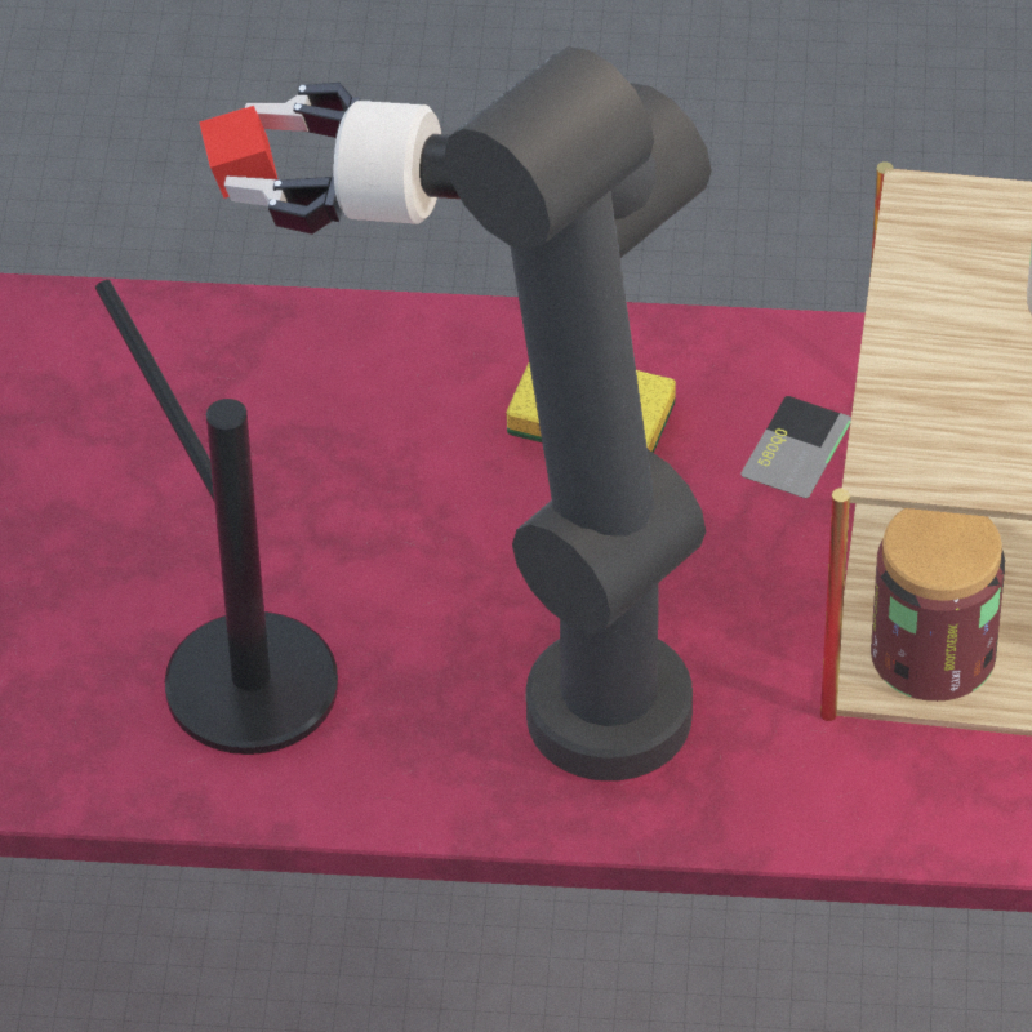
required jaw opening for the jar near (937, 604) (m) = 0.09
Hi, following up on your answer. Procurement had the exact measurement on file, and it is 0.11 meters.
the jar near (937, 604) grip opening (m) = 0.11
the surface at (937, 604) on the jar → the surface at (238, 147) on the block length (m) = 0.72
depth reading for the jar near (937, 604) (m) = 4.17
